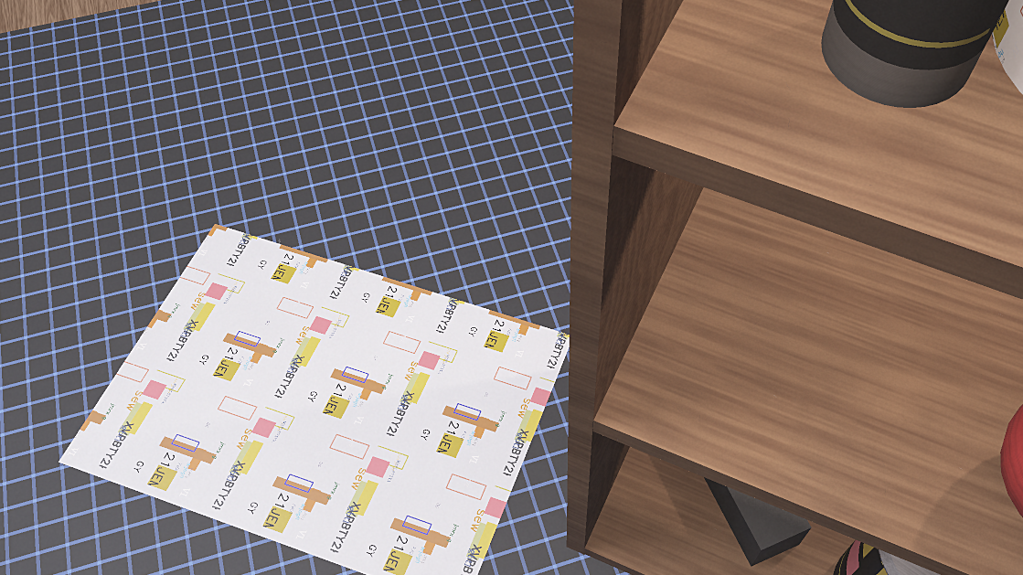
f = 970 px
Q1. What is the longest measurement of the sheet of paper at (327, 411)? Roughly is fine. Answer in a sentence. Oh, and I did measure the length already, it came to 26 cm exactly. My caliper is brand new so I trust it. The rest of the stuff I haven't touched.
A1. The longest visible dimension of the sheet of paper at (327, 411) is 26 cm.

